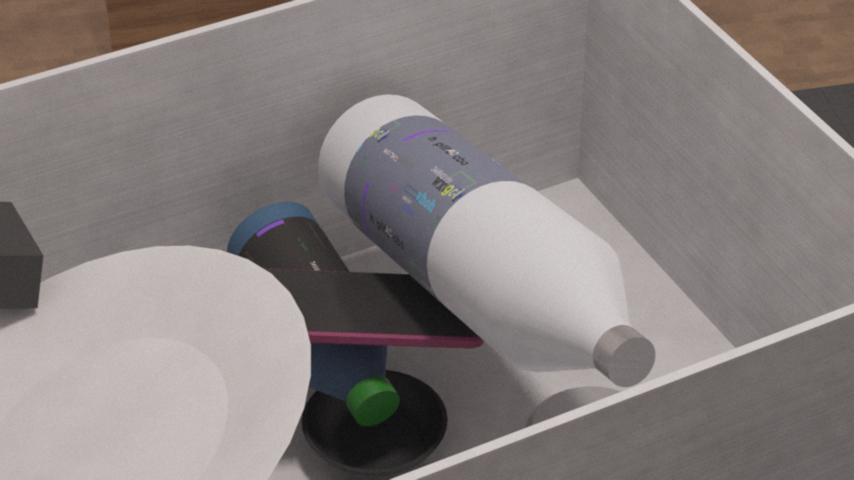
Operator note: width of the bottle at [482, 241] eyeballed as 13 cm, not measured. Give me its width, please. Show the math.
Distance ≈ 121.8 cm
Edge pixels: (447, 307), (535, 190)
Apparent size = √((535 - 447)² + (307 - 190)²) = 146 px
Focal length ≈ 2090 px
Physical size = distance · apparent size / focal length = 121.8 · 146 / 2090 = 8.5 cm
